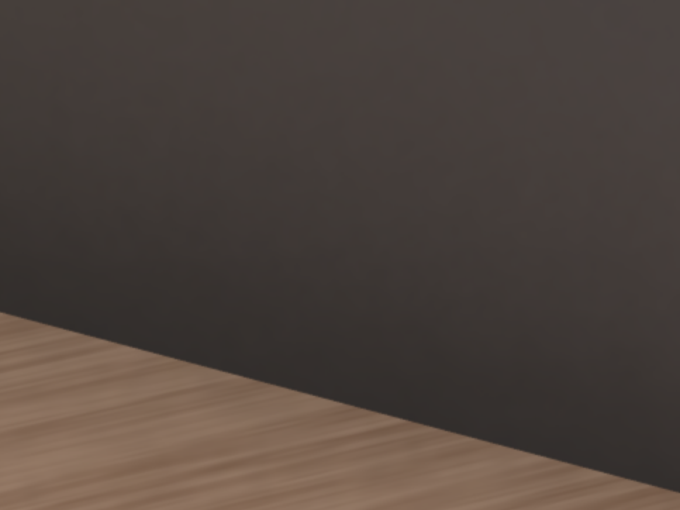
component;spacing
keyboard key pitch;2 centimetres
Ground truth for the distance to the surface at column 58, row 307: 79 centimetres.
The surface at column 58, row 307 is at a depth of 79 centimetres.
